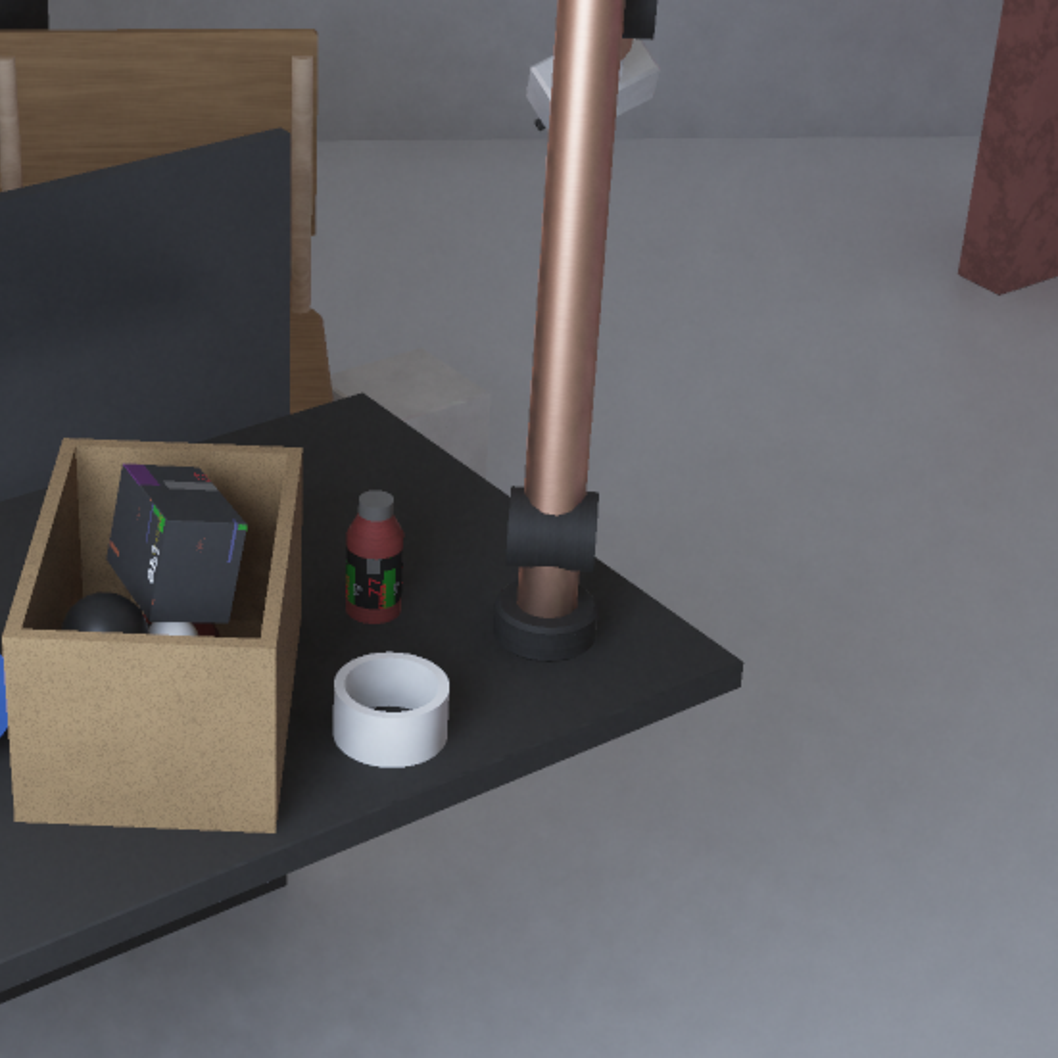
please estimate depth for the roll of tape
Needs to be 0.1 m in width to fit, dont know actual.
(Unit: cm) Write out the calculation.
True span ≈ 8.8 cm
Opposite edges: (335, 708), (447, 712)
Span in the image = √((447 - 335)² + (712 - 708)²) = 112 px
Focal length ≈ 2410 px
Distance from the camera = focal length × true span / span in the image = 2410 × 8.8 / 112 = 189.4 cm
